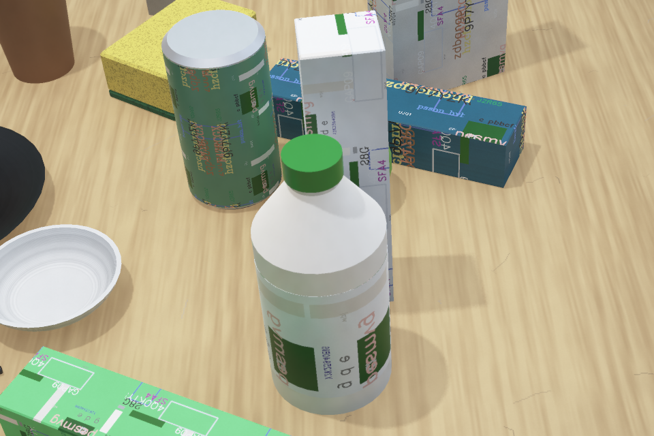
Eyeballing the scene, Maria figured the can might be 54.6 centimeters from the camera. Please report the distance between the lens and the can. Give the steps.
Physical span: about 13.3 cm
Edges: (208, 11), (241, 208)
Span in the image = sqrt((241 - 208)^2 + (208 - 11)^2) = 200 px
Focal length: about 1070 px
Depth = focal length * physical span / span in the image = 1070 * 13.3 / 200 = 71.2 cm
